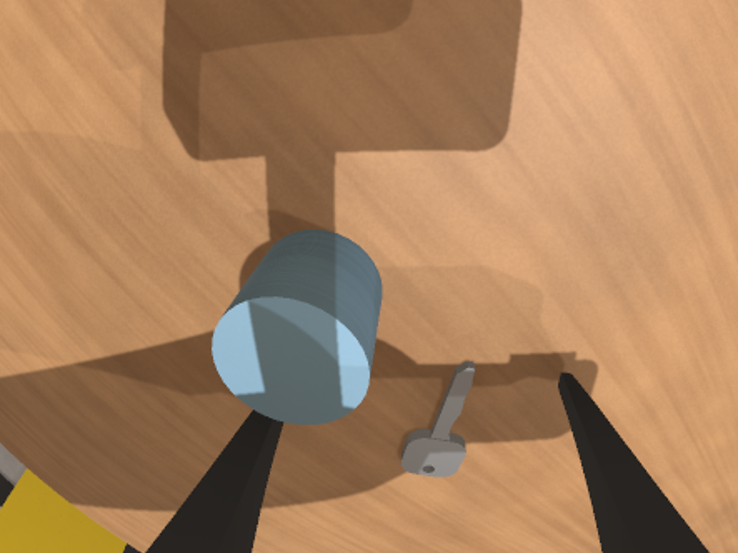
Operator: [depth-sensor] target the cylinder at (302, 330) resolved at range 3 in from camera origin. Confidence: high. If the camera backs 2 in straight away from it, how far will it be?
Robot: 5 in
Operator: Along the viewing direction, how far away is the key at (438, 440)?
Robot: around 4.9 in
